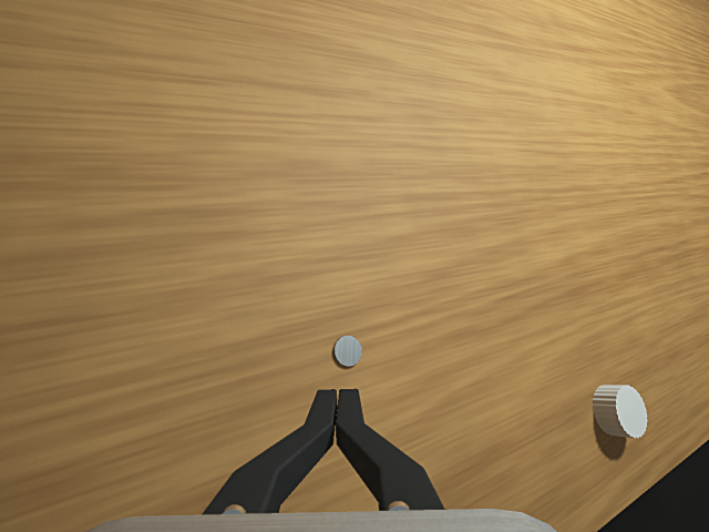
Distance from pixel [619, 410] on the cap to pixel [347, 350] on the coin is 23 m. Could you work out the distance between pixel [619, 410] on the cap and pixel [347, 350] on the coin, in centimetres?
It looks closer to 22.7 centimetres, so I'd double-check that 23 m.
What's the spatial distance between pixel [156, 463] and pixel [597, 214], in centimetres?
roughly 42.5 centimetres
